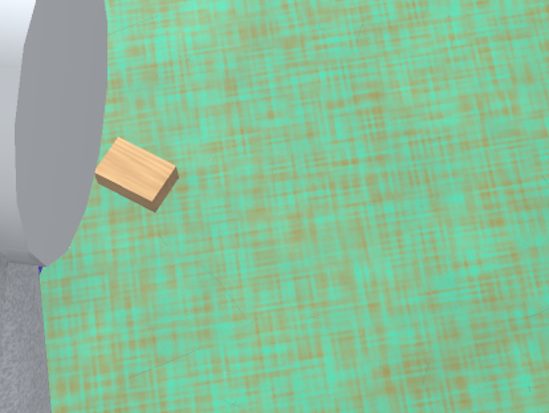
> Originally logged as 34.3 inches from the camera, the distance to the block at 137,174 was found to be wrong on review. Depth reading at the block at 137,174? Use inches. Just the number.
30.8
